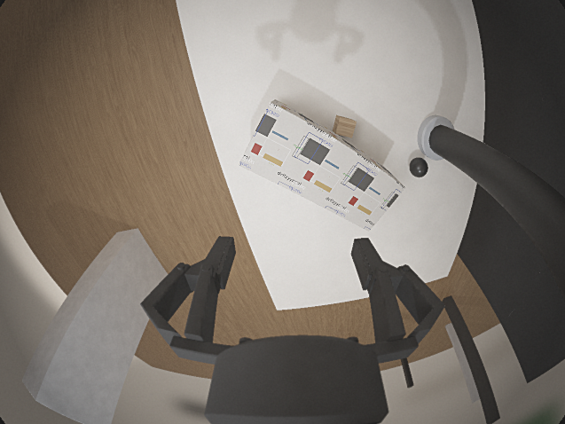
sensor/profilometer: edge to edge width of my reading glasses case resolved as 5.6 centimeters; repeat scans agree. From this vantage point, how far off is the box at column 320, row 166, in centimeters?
28.7

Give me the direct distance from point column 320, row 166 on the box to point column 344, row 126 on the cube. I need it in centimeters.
9.6

